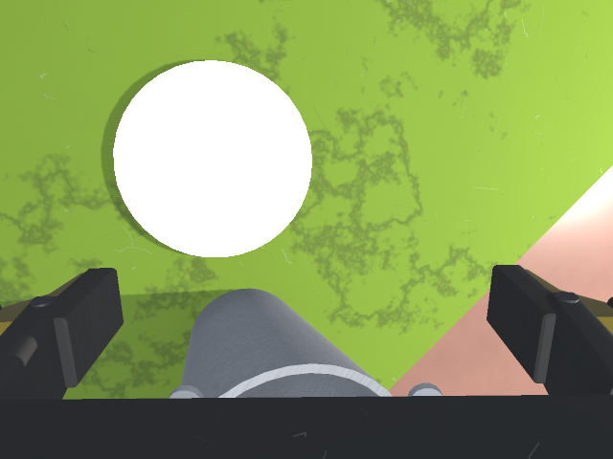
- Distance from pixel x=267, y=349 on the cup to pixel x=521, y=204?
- Approximately 0.201 meters
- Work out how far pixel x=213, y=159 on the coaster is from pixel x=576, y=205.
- Approximately 0.227 meters
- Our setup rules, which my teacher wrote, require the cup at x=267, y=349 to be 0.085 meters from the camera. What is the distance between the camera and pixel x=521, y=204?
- Approximately 0.287 meters
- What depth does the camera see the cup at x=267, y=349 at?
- Approximately 0.157 meters
